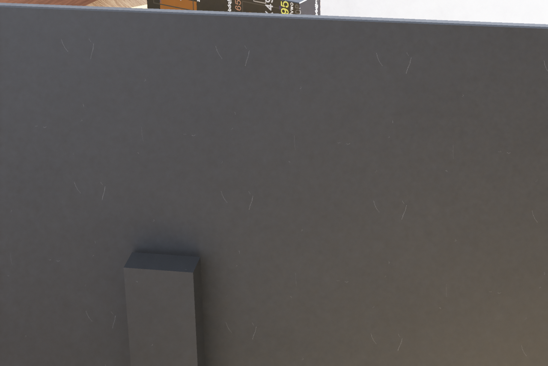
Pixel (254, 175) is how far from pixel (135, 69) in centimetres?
11.9 cm
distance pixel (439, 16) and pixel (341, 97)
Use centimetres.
416.2 cm
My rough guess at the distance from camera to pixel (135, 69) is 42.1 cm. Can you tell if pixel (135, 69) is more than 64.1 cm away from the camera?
yes
